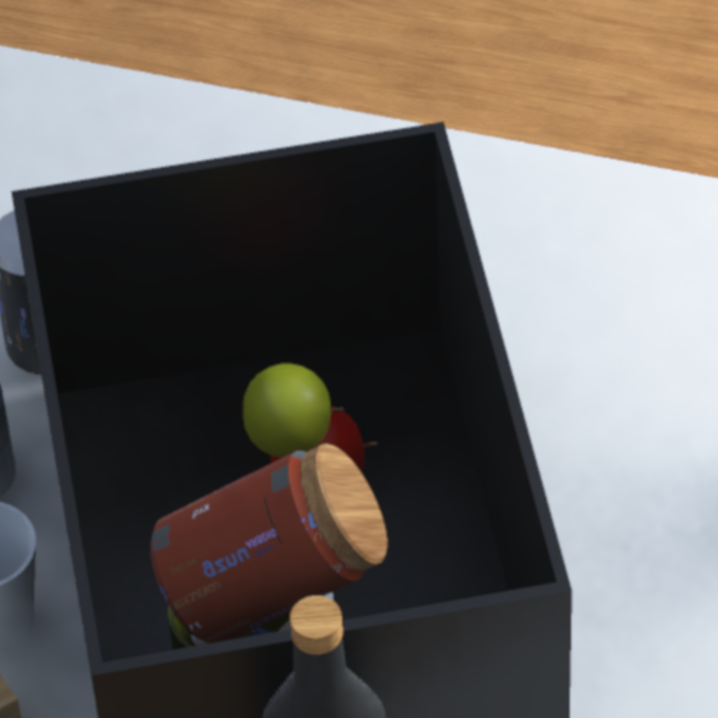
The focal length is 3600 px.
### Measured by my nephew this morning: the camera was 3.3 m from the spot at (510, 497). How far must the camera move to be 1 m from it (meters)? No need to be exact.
2.3 m

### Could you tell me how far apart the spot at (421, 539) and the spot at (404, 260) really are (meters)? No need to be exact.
0.3 m

